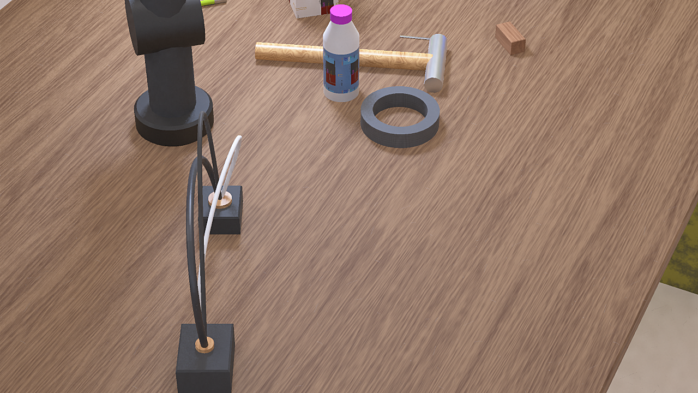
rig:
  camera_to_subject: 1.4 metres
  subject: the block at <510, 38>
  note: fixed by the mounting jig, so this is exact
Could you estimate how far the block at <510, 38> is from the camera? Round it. 1.4 metres.
